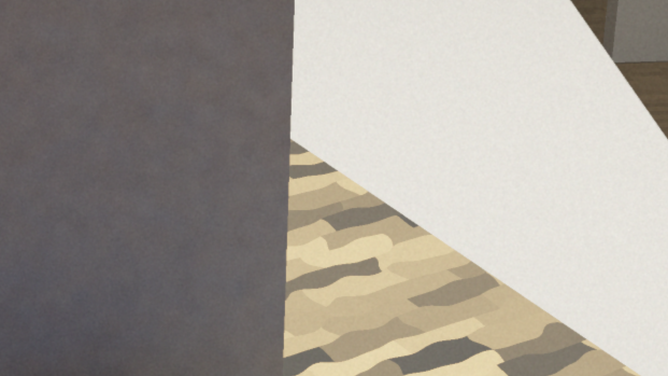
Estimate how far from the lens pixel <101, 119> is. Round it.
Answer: 49 cm
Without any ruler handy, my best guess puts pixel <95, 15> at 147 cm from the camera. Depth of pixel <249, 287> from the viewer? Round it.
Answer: 52 cm
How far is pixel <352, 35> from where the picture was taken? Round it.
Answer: 84 cm
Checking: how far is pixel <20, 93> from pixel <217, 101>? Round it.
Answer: 5 cm
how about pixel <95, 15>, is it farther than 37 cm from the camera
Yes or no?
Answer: Yes
